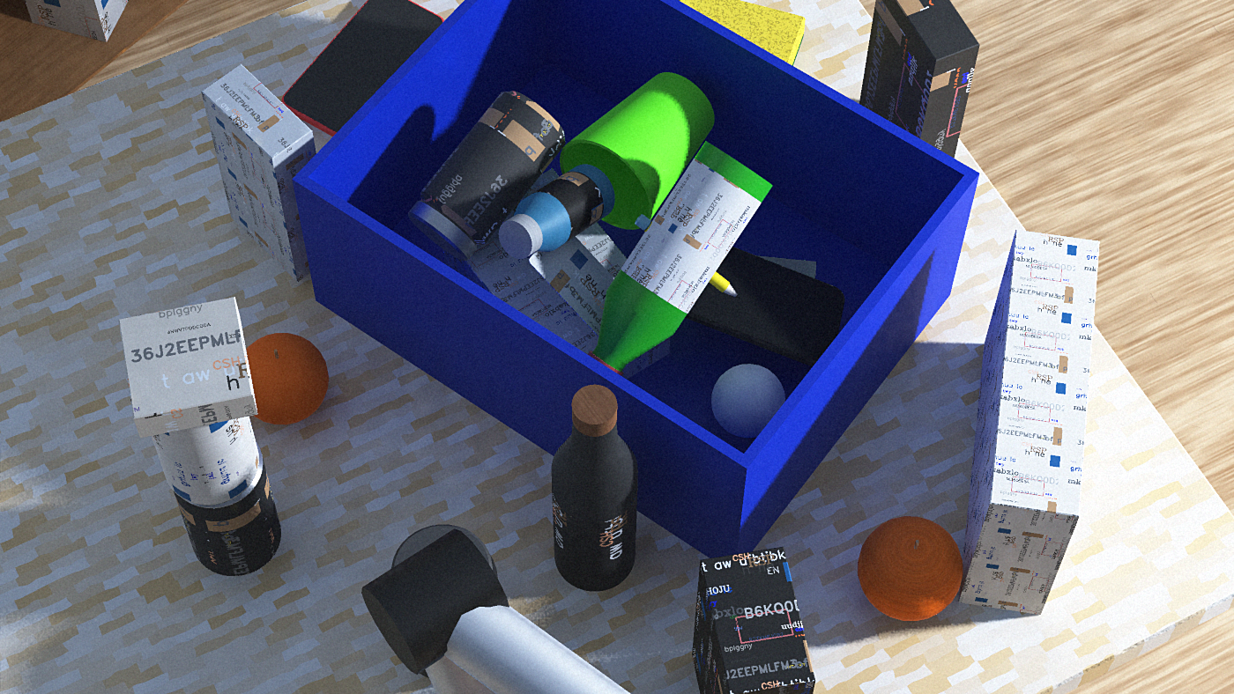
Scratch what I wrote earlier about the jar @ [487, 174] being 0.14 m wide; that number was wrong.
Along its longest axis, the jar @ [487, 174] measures 0.13 m.
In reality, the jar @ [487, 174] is 0.06 m wide.
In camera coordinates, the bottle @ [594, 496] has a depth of 1.64 m.
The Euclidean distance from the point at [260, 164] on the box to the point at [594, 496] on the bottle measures 0.37 m.
